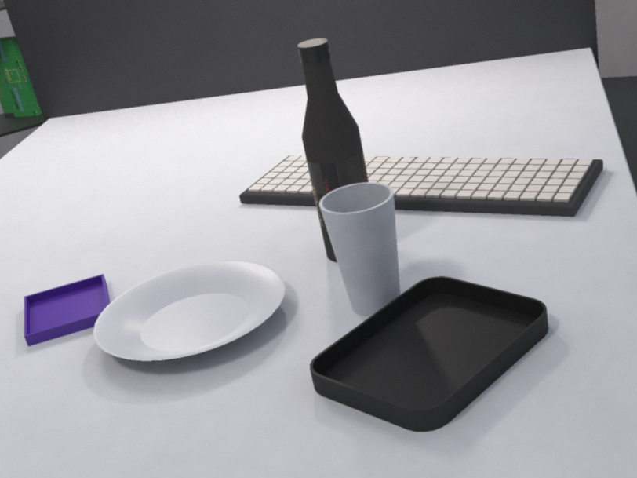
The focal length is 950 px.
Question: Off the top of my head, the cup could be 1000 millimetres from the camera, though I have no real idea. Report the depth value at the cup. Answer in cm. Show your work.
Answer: Physical size ≈ 11.9 cm
Opposite edges: (351, 184), (389, 302)
Apparent size = √((389 − 351)² + (302 − 184)²) = 124 px
Distance = focal length × physical size ÷ apparent size = 950 × 11.9 ÷ 124 = 91.2 cm
